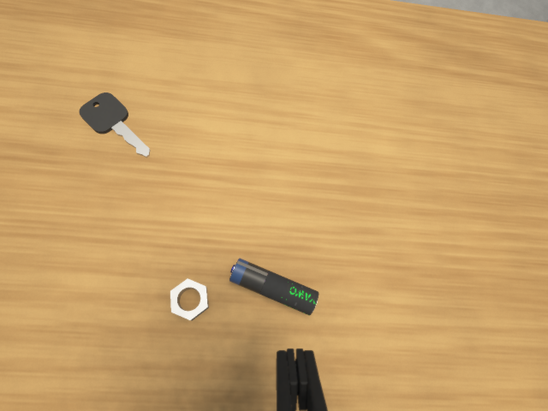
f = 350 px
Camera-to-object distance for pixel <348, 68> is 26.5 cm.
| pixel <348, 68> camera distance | 26.5 cm |
